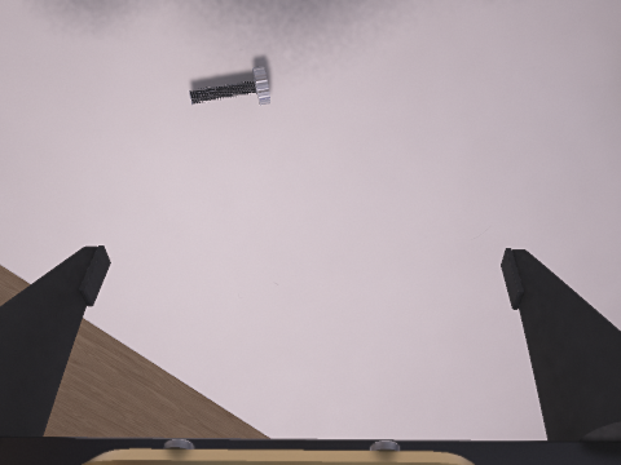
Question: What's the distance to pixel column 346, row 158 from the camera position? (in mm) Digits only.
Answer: 325

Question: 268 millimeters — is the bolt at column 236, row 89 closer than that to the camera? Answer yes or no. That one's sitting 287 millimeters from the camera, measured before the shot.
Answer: no

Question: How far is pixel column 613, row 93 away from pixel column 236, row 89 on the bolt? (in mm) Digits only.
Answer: 230

